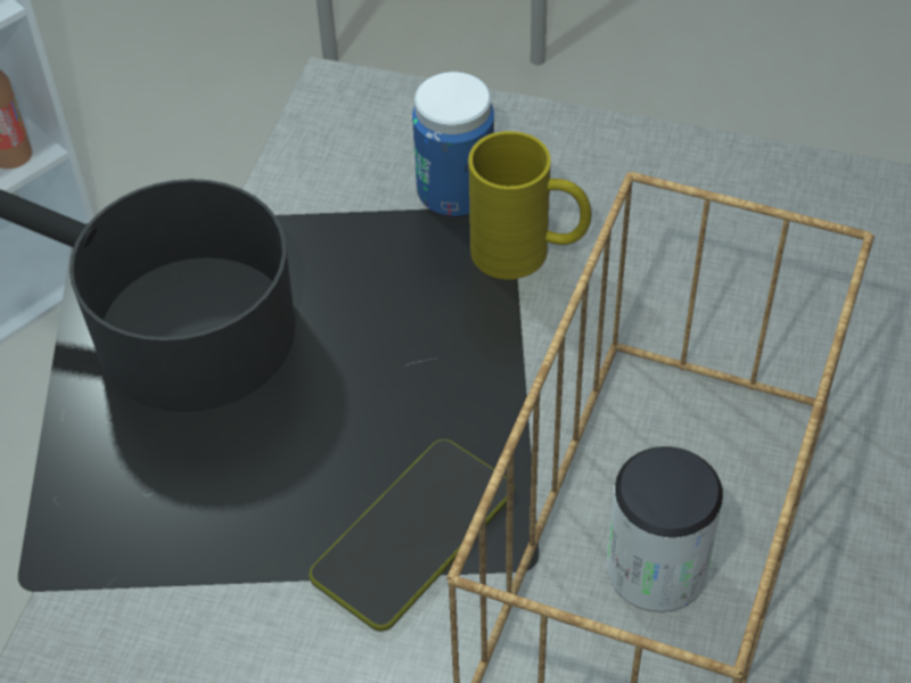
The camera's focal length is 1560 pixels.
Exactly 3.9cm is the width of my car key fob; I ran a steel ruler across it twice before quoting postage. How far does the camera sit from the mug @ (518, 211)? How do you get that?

Actual span ~ 9.9 cm
Endpoints: (469, 205), (590, 205)
Apparent span = 590 - 469 = 121 px
Distance from the camera = focal length * actual span / apparent span = 1560 * 9.9 / 121 = 127.6 cm
